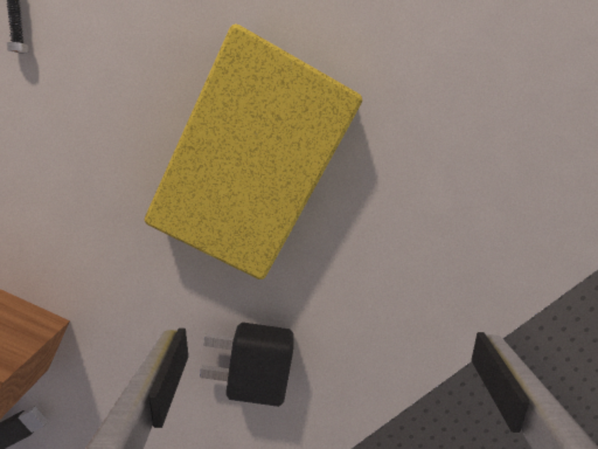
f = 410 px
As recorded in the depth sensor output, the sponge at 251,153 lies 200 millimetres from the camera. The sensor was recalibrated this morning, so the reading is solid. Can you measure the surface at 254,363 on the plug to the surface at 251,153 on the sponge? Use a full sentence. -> Measured point to point, the surface at 254,363 on the plug and the surface at 251,153 on the sponge are 117 millimetres apart.
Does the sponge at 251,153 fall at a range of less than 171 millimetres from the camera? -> No.
